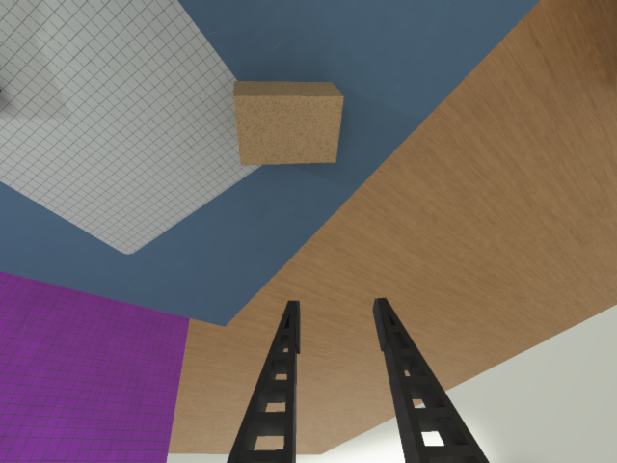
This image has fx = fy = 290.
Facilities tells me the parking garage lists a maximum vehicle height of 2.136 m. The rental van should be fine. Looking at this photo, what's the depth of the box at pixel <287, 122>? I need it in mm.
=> Roughly 256 mm
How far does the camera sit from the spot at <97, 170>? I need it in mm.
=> Roughly 304 mm
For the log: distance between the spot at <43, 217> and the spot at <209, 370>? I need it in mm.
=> Roughly 2592 mm
